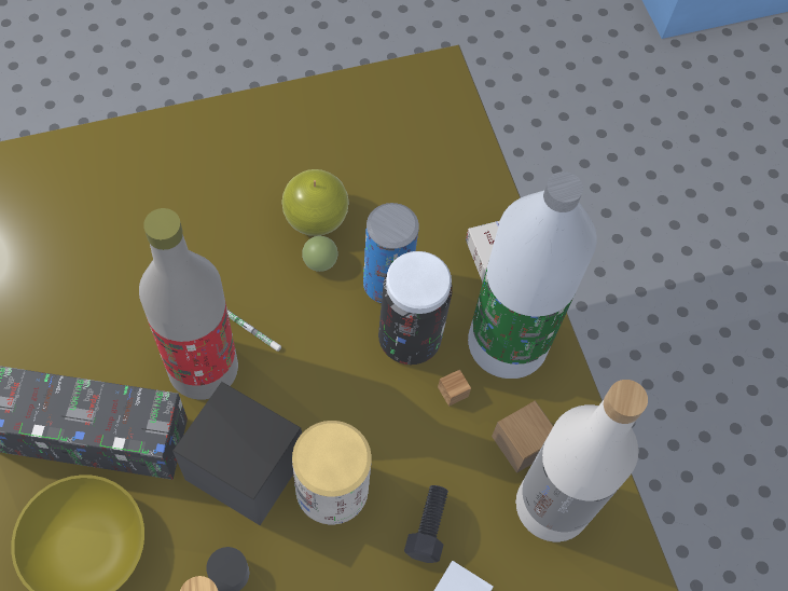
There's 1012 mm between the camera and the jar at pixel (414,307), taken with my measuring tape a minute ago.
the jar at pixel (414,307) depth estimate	1012 mm
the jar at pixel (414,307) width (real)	65 mm
